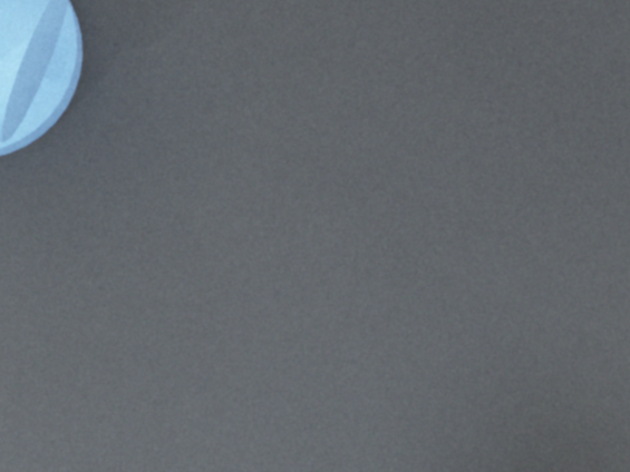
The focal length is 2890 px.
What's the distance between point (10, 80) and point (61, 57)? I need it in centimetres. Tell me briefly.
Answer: 10 cm or so.
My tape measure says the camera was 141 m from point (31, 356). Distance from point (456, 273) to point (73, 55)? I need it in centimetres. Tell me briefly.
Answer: ~21 cm
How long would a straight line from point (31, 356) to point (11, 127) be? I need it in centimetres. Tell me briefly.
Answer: Just about 13 cm.
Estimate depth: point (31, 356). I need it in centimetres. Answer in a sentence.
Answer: It looks closer to 141 cm, so I'd double-check that 141 m.
